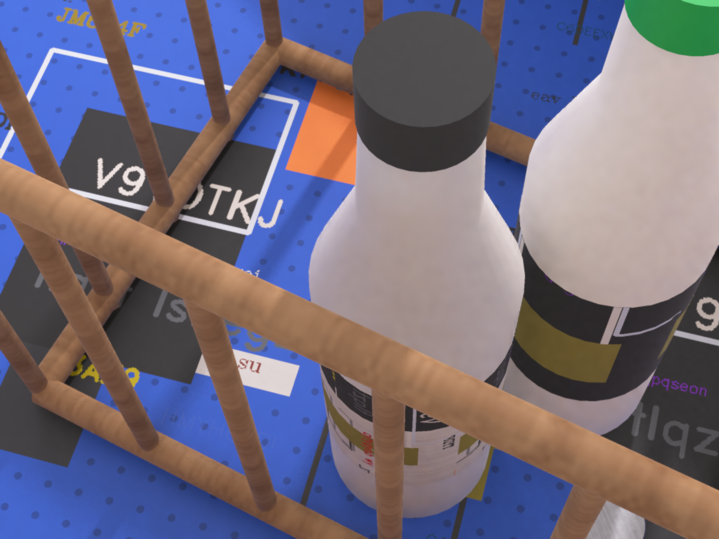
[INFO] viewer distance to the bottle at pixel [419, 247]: 28 centimetres.
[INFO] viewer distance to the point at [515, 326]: 33 centimetres.
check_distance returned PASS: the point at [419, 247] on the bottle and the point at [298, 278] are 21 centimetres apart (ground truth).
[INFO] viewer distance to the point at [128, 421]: 42 centimetres.
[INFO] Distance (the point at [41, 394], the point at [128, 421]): 6 centimetres.
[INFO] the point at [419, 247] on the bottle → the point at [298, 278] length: 21 centimetres.
